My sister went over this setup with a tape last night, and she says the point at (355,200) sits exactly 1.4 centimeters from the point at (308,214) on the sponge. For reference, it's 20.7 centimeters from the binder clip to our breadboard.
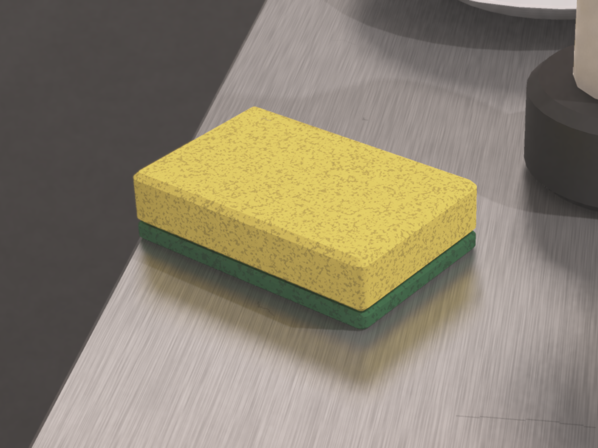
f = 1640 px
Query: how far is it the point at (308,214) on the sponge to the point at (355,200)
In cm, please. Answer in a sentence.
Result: It comes to 1.4 centimeters.
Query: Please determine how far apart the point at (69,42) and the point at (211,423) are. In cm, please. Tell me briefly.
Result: Straight line: 175.3 centimeters.
